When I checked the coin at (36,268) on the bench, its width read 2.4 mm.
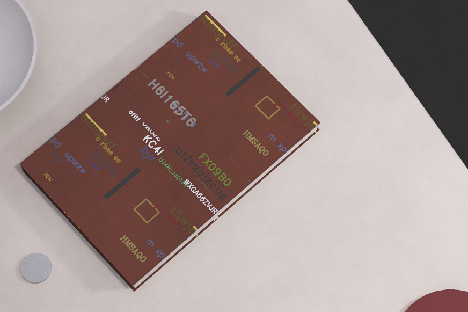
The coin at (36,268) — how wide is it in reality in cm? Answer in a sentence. 2.4 mm can't be right. It looks like about 2.4 cm.
